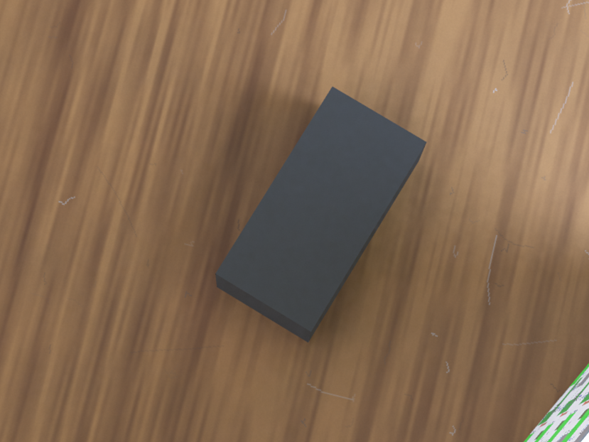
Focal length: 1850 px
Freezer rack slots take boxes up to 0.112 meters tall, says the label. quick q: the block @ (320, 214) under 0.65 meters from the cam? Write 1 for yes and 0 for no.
0

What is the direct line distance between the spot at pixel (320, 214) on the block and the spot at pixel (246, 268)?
~0.041 meters

